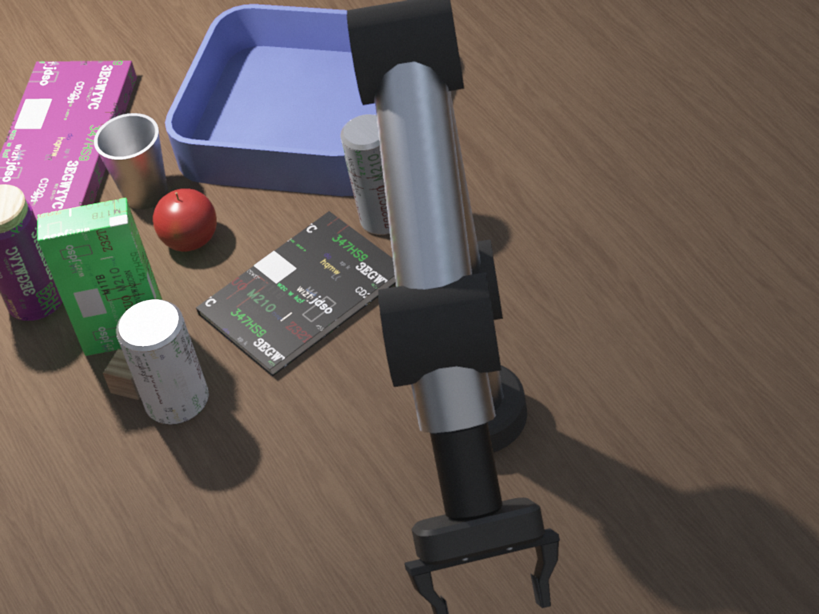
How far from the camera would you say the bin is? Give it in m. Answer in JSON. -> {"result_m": 2.29}
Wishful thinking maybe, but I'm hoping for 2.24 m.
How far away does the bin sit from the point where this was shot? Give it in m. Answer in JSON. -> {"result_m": 2.29}
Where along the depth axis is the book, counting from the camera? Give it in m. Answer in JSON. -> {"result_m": 2.08}
